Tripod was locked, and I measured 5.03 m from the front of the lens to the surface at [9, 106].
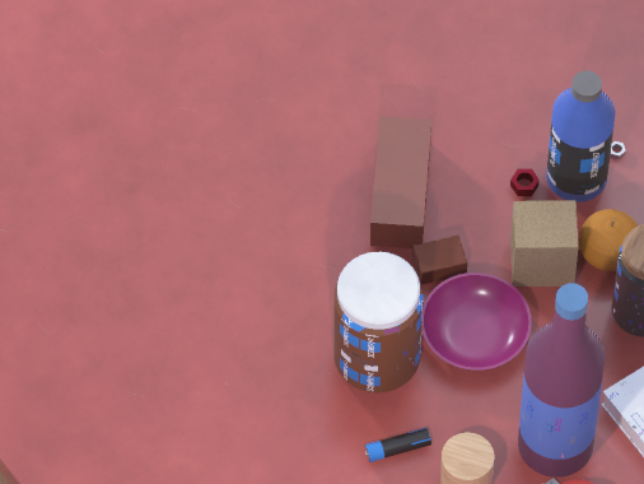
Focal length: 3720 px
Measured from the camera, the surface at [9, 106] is 5.03 m away.
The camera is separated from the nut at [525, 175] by 4.96 m.
